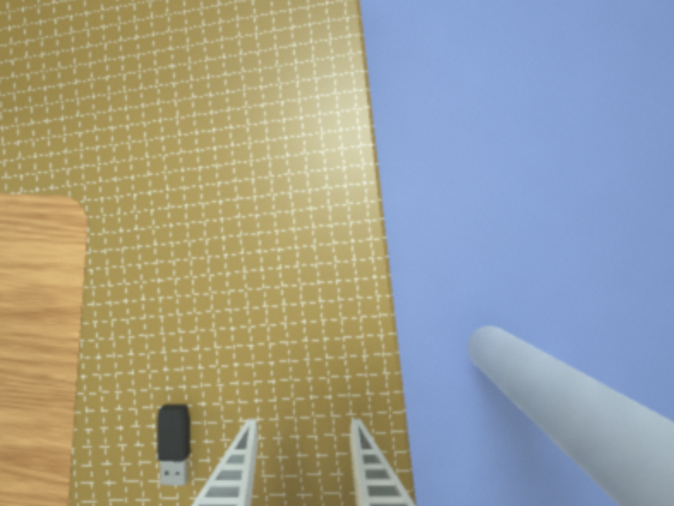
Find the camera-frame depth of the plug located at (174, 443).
The plug located at (174, 443) sits about 7.3 inches away.

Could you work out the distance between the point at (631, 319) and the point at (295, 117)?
Straight line: 35.1 inches.

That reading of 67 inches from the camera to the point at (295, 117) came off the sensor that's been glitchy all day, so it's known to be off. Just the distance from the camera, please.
I'd say 7.5 inches.

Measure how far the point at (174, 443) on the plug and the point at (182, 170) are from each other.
Roughly 5.1 inches in a straight line.

